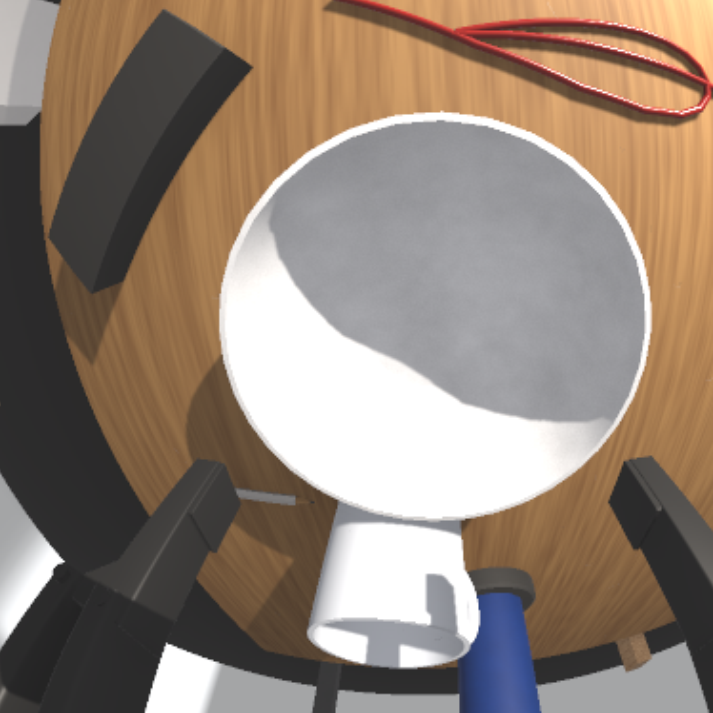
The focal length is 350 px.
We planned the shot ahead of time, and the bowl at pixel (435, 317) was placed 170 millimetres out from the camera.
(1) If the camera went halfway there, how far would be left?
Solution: 85 millimetres
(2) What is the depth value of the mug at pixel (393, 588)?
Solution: 137 millimetres
